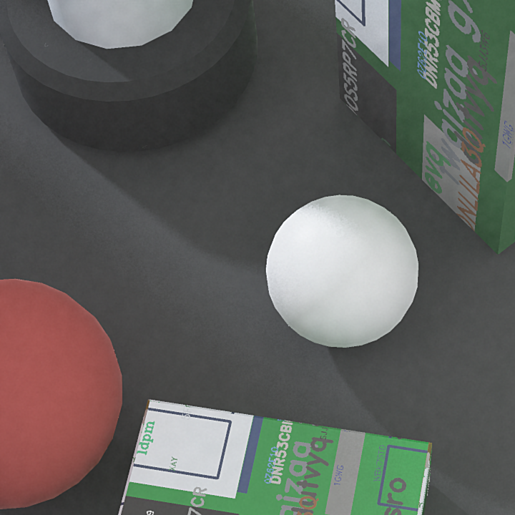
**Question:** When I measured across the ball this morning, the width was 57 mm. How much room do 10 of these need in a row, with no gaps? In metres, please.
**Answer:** 0.57m

